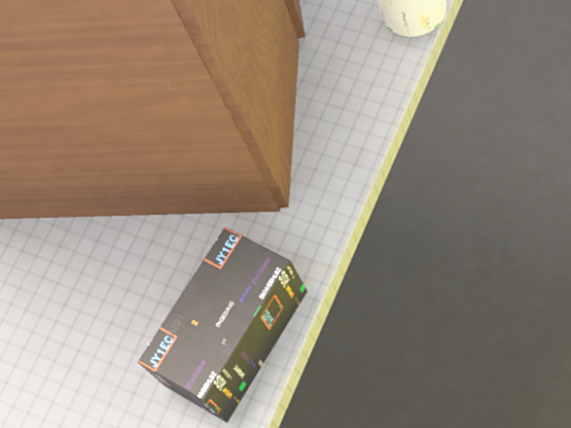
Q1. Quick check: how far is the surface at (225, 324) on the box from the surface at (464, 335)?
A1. 1057 millimeters

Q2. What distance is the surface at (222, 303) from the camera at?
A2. 890 millimeters

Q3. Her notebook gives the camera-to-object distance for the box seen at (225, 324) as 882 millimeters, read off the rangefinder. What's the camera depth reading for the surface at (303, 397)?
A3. 1890 millimeters

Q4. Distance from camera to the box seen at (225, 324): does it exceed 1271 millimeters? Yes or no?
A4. no

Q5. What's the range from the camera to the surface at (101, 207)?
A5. 1009 millimeters

